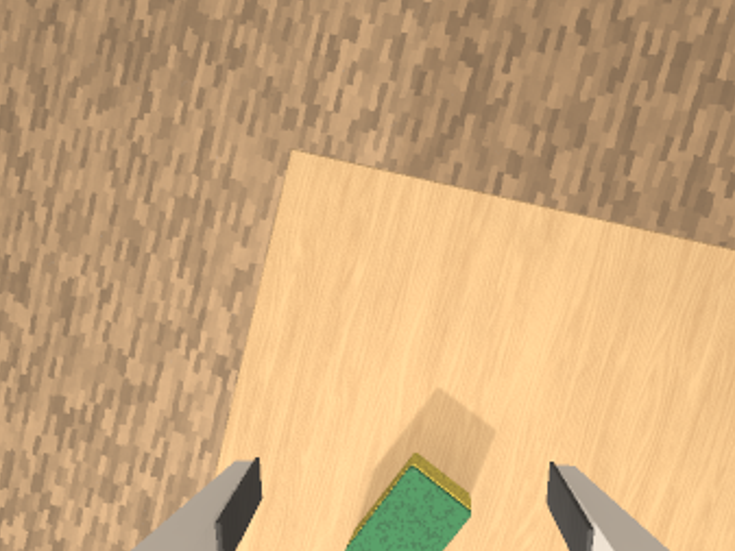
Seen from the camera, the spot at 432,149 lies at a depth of 48.8 inches.
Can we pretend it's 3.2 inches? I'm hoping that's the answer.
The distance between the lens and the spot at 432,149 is 48.8 inches.
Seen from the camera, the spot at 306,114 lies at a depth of 51.8 inches.
